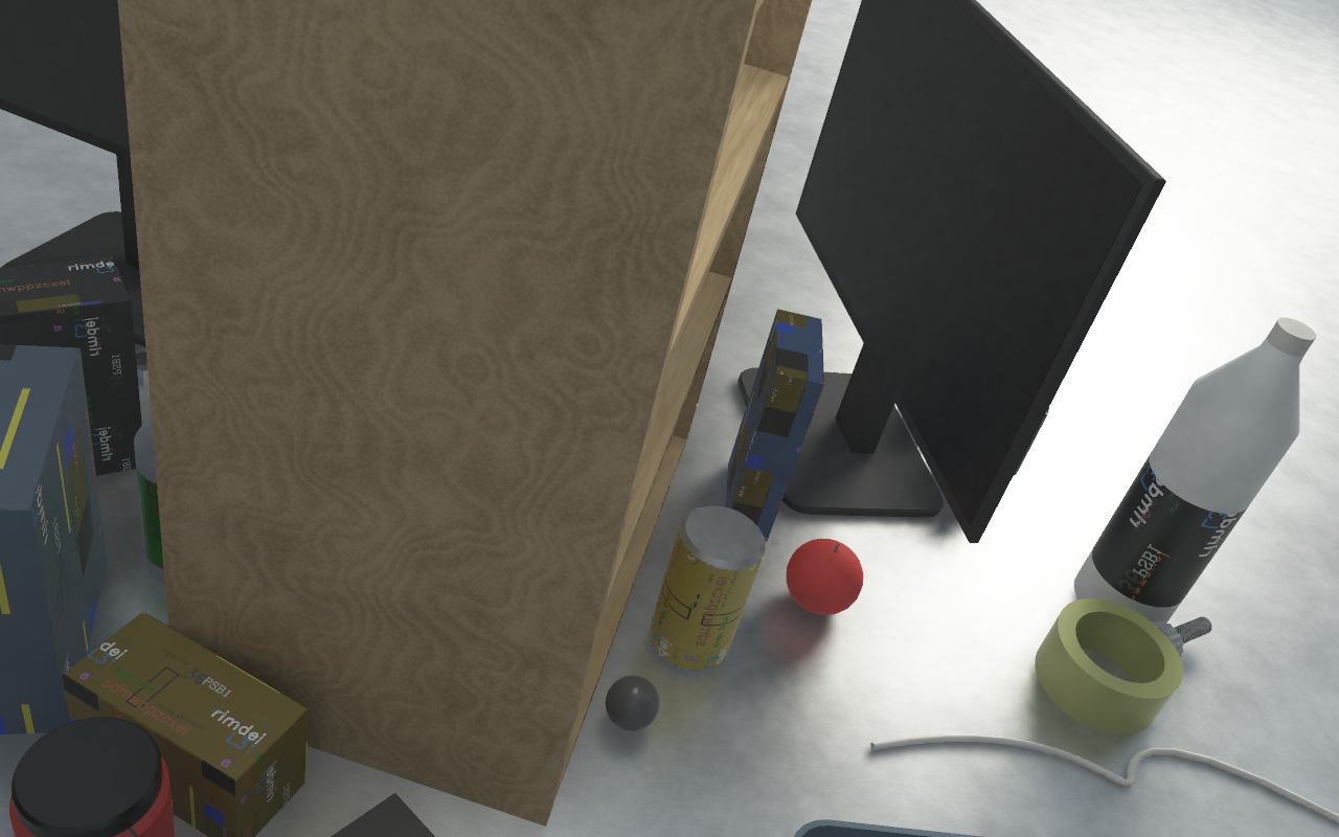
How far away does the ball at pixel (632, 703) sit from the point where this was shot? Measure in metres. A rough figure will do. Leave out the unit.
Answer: 0.83
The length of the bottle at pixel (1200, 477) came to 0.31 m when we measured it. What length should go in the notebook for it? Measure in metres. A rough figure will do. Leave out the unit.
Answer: 0.31
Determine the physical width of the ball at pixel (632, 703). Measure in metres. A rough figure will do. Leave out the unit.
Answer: 0.04
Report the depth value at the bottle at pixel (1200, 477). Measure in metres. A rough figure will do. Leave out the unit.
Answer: 1.02
